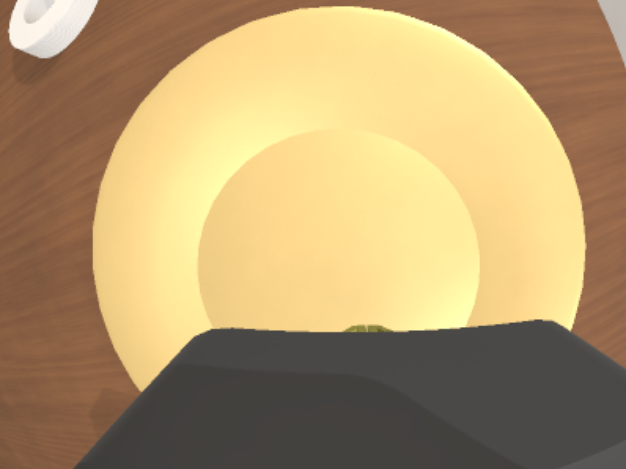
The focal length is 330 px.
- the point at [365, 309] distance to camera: 0.124 m.
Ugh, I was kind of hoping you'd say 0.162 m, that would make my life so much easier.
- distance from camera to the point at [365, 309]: 0.124 m.
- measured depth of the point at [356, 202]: 0.119 m.
